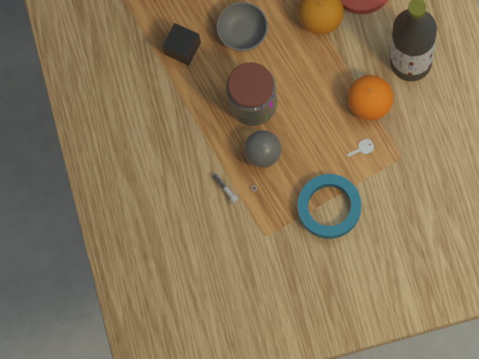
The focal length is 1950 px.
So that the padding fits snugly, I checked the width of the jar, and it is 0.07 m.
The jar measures 0.07 m across.
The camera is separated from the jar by 2.86 m.
